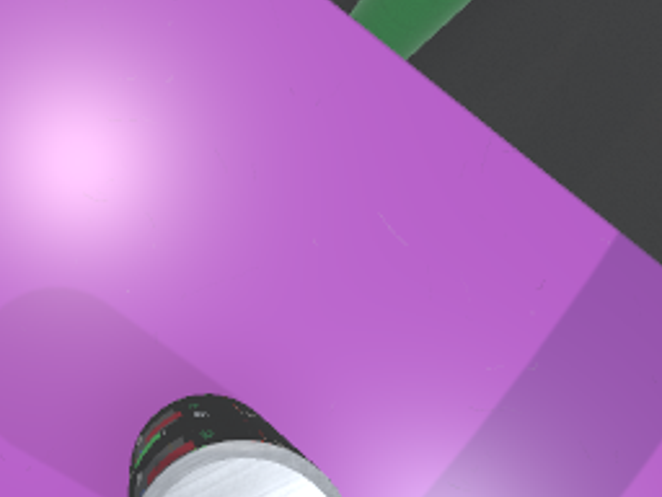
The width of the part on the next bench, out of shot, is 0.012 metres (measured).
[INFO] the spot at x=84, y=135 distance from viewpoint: 0.321 metres
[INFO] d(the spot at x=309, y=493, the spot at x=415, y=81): 0.207 metres
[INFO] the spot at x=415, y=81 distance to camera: 0.359 metres
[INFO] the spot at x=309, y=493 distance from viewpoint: 0.212 metres
